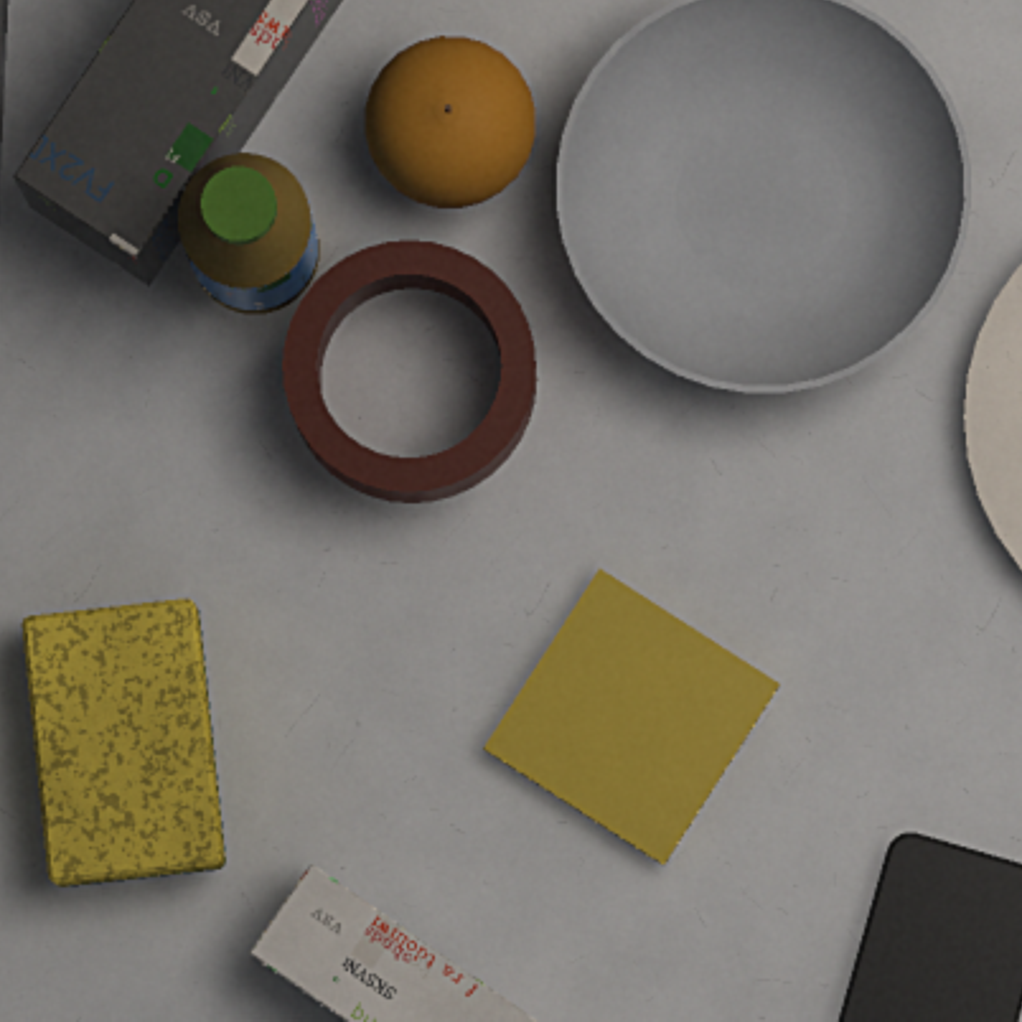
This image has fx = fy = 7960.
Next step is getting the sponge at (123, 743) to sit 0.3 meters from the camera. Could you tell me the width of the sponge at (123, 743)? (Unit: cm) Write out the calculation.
Depth ≈ 326.0 cm
Edges: (37, 752), (211, 733)
Apparent size = √((211 − 37)² + (752 − 733)²) = 175 px
True size = depth × apparent size ÷ focal length = 326.0 × 175 ÷ 7960 = 7.2 cm
